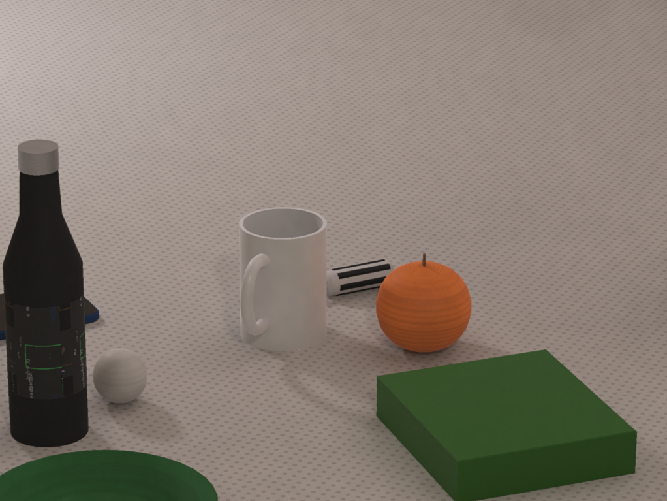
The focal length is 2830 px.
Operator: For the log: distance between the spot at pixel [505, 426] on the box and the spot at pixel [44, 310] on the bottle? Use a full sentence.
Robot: The 3D distance between the spot at pixel [505, 426] on the box and the spot at pixel [44, 310] on the bottle comes to 35 centimetres.
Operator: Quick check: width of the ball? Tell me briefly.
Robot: In reality, the ball is 4 centimetres wide.
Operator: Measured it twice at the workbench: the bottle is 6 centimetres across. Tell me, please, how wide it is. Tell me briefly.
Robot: Width-wise, the bottle comes in at 6 centimetres.
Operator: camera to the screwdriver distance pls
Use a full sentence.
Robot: In camera coordinates, the screwdriver has a depth of 243 centimetres.
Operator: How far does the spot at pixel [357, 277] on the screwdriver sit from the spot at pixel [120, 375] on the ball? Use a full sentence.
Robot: A string stretched from the spot at pixel [120, 375] on the ball to the spot at pixel [357, 277] on the screwdriver would measure 30 centimetres.
